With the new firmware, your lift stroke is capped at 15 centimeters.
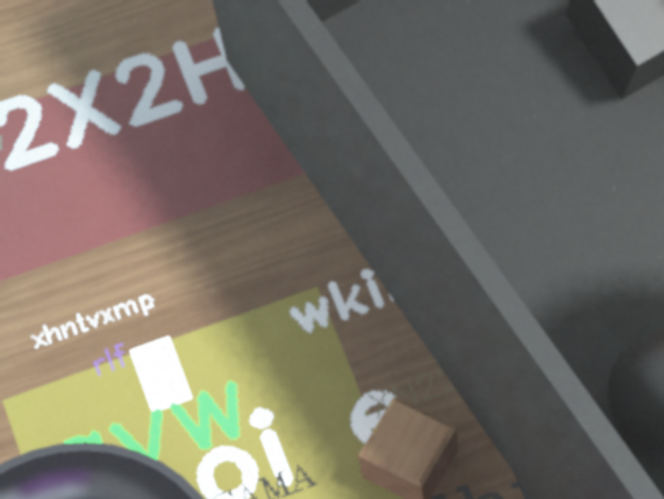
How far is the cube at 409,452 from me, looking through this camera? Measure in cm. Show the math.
Actual span: about 2.7 cm
Edges: (372, 433), (444, 471)
Apparent span = sqrt((444 - 372)^2 + (471 - 433)^2) = 81 px
Focal length: about 2350 px
Distance = focal length * actual span / apparent span = 2350 * 2.7 / 81 = 78.3 cm
